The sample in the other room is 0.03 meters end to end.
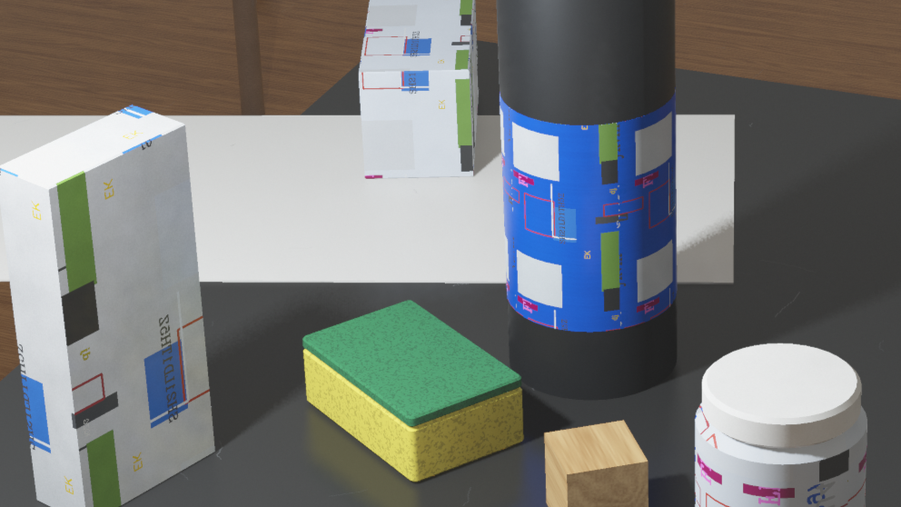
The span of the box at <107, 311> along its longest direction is 0.19 meters.
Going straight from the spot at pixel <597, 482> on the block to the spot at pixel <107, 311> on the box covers 0.24 meters.
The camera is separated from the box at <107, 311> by 1.43 meters.
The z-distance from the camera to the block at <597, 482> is 1.41 meters.
